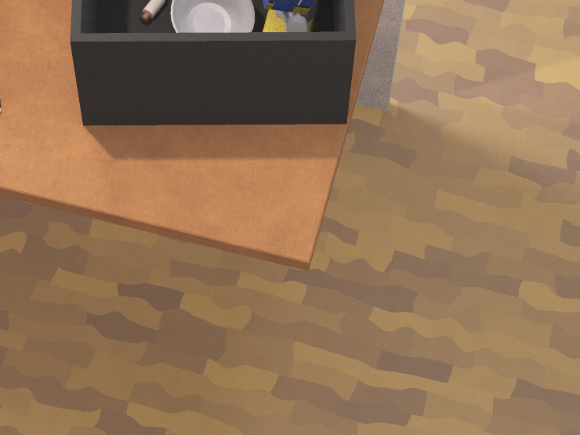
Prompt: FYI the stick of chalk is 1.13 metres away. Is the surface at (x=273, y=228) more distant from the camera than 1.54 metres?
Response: Yes.

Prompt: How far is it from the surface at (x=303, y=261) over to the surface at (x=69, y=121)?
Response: 0.4 metres.

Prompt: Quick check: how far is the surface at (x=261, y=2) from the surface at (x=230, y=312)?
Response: 0.71 metres.

